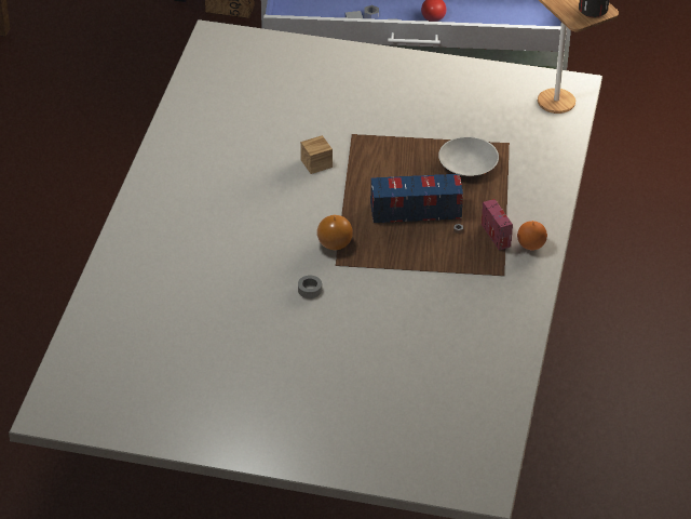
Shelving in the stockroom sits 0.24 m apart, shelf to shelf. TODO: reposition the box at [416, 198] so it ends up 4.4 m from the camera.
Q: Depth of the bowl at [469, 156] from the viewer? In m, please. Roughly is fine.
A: 4.7
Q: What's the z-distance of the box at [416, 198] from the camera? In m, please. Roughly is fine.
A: 4.5
